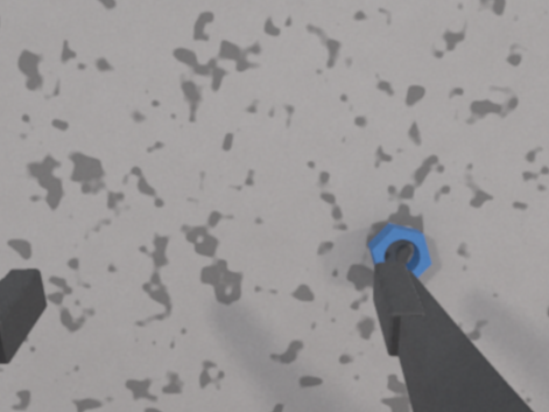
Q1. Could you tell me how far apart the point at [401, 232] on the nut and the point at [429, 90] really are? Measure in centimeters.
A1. 4.4 cm or so.

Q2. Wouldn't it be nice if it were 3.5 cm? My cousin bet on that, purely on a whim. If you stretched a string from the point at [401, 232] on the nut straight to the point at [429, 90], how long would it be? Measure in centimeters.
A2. They're about 4.4 cm apart.

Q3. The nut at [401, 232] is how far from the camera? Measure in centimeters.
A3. It's roughly 17.5 cm from the lens.

